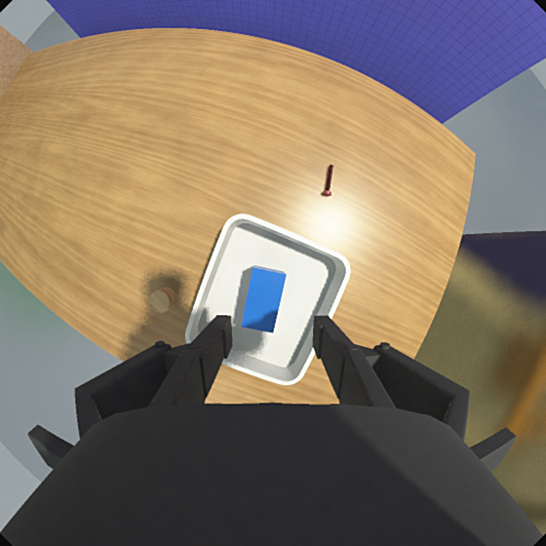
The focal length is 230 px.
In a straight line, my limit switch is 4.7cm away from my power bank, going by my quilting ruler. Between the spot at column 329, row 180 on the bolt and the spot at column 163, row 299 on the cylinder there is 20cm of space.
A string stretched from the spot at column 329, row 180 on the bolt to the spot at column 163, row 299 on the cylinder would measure 20cm.
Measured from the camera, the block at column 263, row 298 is 19.4cm away.
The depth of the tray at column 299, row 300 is 23cm.
